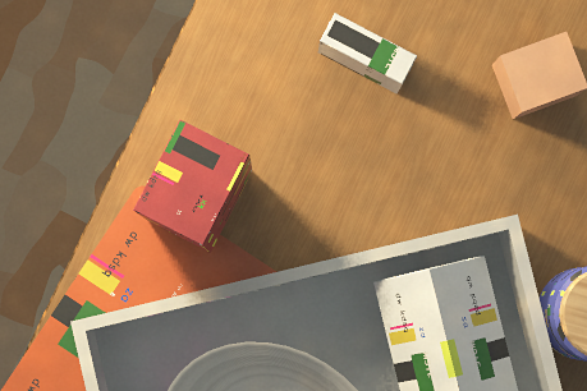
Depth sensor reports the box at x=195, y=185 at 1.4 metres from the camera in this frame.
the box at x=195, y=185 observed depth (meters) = 1.4
